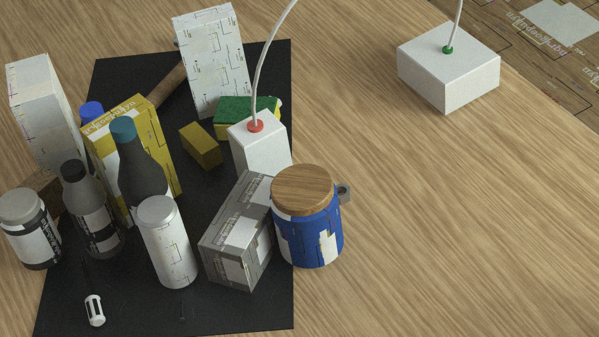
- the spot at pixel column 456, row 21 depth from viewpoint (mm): 1288
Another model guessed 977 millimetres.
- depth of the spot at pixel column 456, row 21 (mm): 1288
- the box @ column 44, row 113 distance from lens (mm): 1222
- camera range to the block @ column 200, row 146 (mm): 1287
